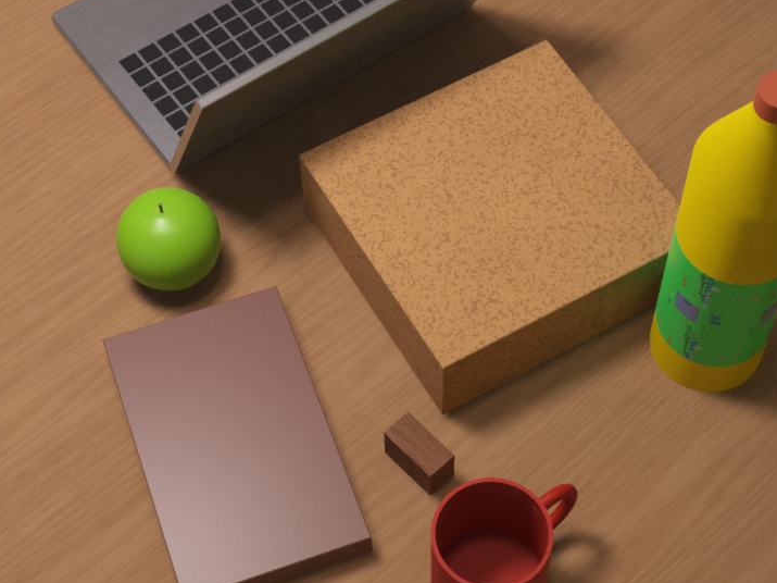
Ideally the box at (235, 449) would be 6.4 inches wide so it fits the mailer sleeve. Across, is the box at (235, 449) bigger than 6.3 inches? No
